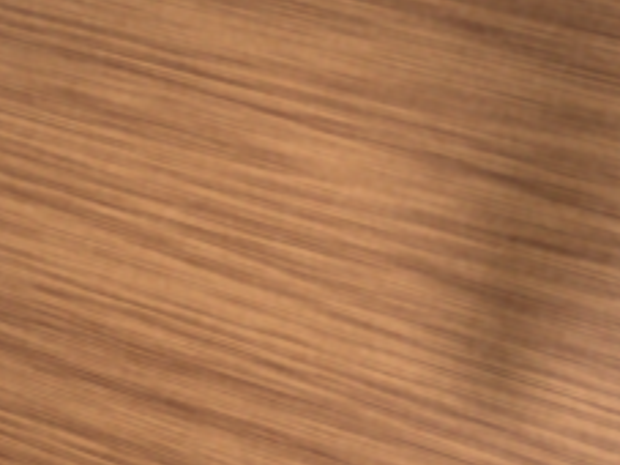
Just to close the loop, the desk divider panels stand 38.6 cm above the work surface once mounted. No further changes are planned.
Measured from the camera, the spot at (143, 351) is 13.9 cm away.
